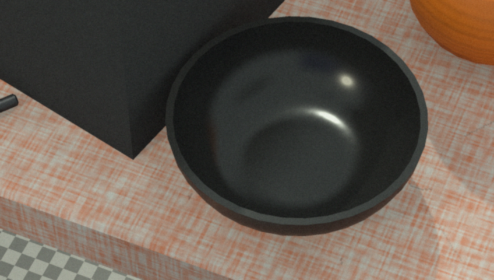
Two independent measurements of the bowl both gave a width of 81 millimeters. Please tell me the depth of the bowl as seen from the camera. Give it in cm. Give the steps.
True span ≈ 8.1 cm, as given
Edges: (166, 126), (427, 126)
Span in the image = 427 − 166 = 261 px
Focal length ≈ 1550 px
Depth = focal length × true span ÷ span in the image = 1550 × 8.1 ÷ 261 = 48.1 cm
